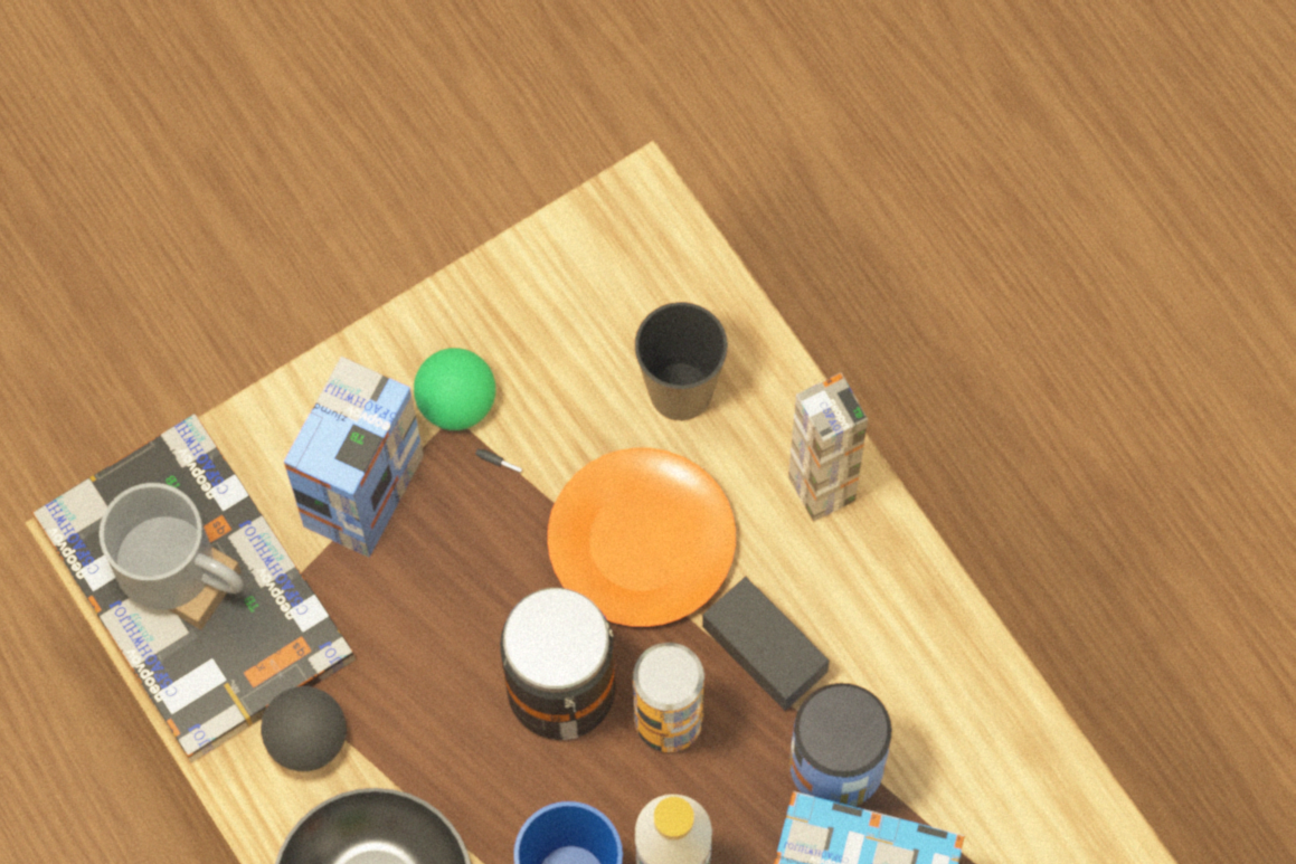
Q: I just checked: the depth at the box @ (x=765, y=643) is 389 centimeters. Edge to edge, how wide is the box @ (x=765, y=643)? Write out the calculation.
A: Distance = 389.0 cm (from the question)
Edges: (741, 665), (788, 619)
Size in pixels = √((788 - 741)² + (665 - 619)²) = 66 px
Focal length ≈ 3630 px
Physical size = distance · size in pixels / focal length = 389.0 · 66 / 3630 = 7.1 cm
